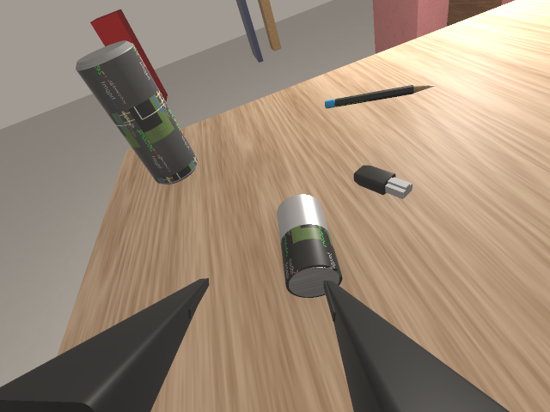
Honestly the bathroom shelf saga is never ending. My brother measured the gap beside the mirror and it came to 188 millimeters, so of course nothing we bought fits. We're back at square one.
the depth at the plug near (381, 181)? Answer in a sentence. Relative to the camera, the plug near (381, 181) sits at a depth of 221 millimeters.
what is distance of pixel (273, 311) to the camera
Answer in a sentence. Relative to the camera, pixel (273, 311) sits at a depth of 183 millimeters.
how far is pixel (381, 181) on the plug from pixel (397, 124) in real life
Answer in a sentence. From pixel (381, 181) on the plug to pixel (397, 124) it is 99 millimeters.
